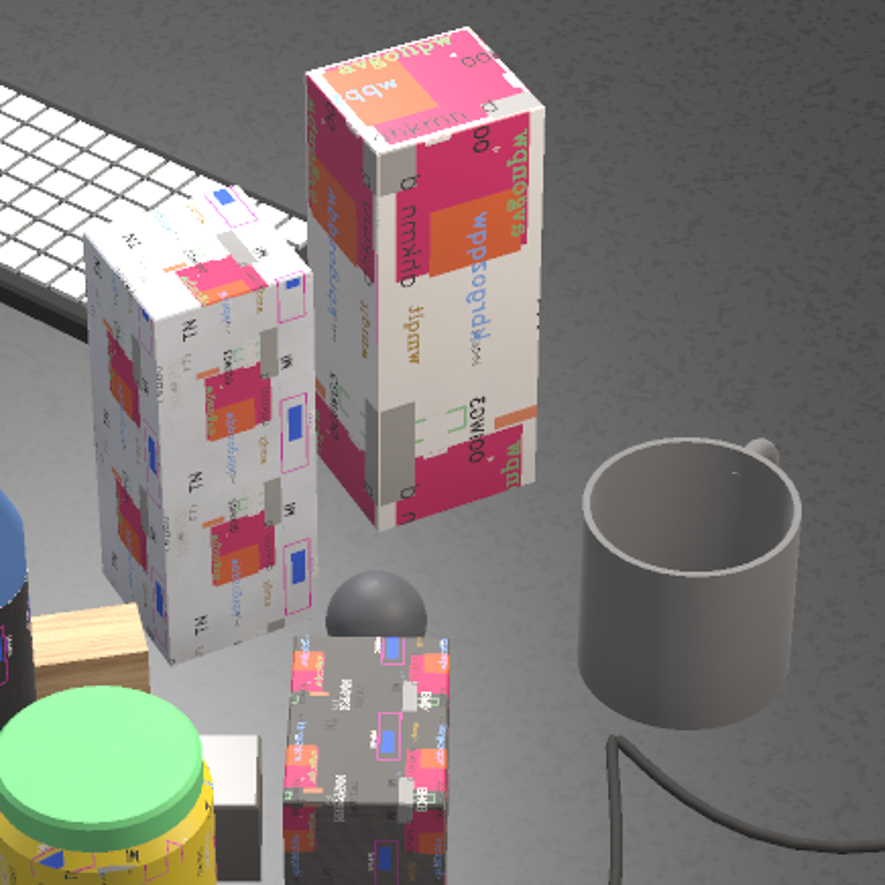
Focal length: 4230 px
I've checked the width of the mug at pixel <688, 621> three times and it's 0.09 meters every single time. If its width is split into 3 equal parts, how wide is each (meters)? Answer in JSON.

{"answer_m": 0.03}

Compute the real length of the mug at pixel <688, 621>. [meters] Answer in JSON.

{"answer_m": 0.13}

